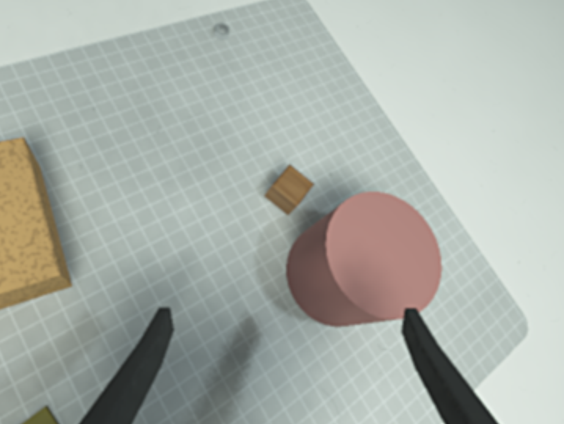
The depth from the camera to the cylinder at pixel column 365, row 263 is 7 in.
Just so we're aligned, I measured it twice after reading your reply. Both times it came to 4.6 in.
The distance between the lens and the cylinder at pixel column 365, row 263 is 4.6 in.
